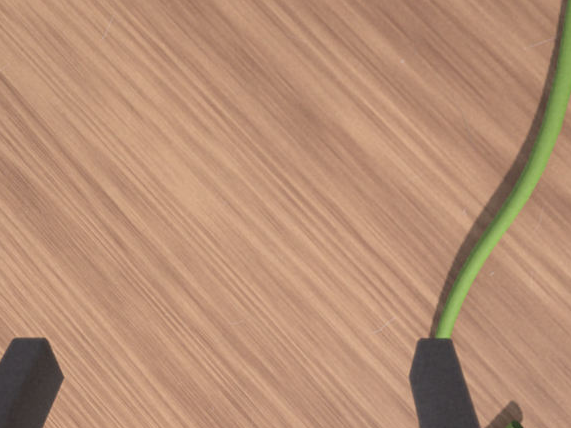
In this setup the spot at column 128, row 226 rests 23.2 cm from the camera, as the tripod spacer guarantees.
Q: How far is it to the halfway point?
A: 11.6 cm
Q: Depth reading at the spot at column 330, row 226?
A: 18.4 cm
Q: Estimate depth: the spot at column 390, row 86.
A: 15.6 cm
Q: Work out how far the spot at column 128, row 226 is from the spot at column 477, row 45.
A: 16.9 cm
